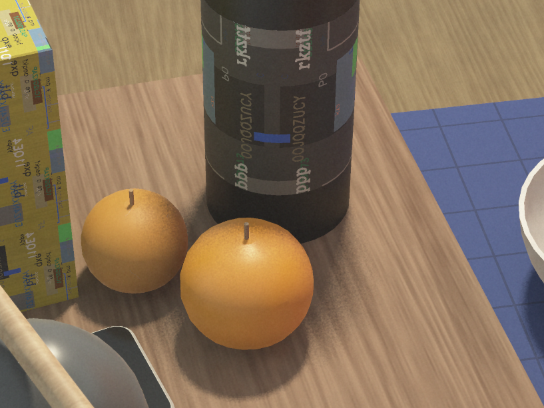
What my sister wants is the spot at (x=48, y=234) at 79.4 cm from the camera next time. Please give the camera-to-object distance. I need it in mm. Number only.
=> 852
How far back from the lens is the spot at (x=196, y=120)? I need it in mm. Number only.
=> 1015
